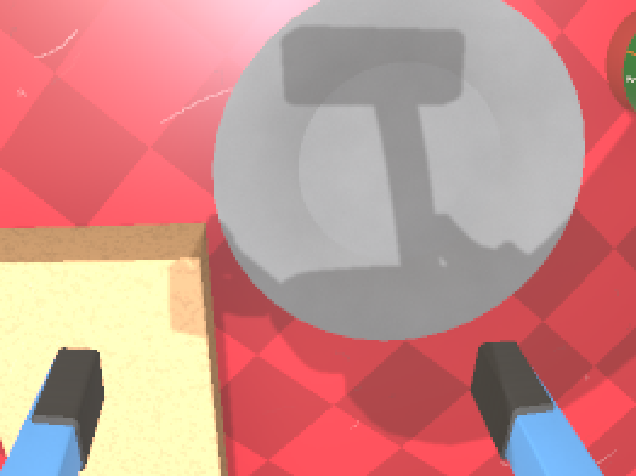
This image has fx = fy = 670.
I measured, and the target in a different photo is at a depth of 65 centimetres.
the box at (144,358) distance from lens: 26 centimetres
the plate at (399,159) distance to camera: 27 centimetres
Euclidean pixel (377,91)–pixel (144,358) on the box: 14 centimetres
